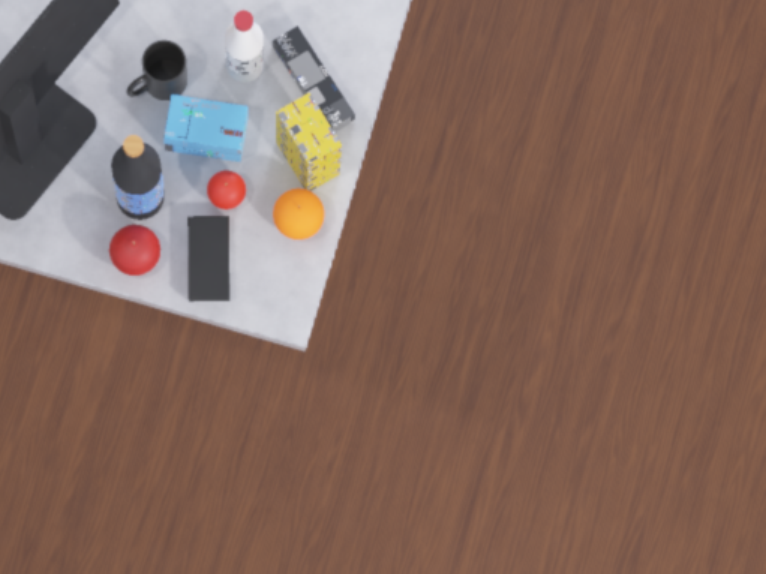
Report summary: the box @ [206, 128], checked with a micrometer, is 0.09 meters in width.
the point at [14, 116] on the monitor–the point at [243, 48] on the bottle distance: 0.41 meters
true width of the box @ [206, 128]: 0.09 meters
